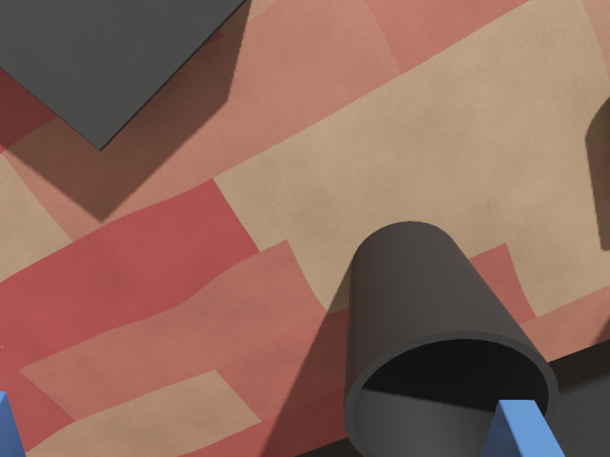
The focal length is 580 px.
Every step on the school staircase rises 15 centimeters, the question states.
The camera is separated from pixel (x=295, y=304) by 26 centimeters.
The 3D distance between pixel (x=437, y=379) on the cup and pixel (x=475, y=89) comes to 11 centimeters.
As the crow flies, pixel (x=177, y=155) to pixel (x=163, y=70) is 5 centimeters.
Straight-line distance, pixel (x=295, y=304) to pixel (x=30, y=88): 14 centimeters.
